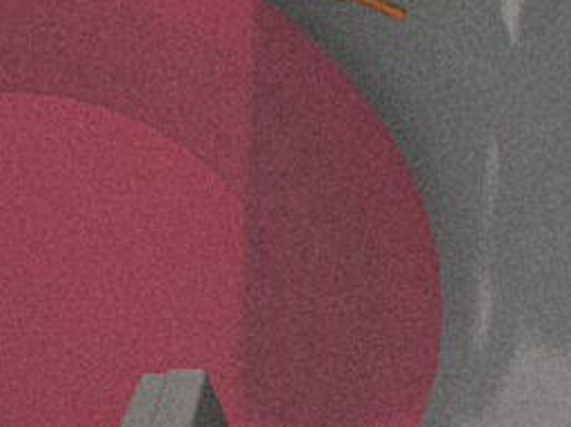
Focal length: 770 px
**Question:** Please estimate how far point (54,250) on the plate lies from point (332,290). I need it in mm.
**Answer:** 91 mm

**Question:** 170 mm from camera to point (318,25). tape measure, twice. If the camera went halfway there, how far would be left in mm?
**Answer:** 85 mm

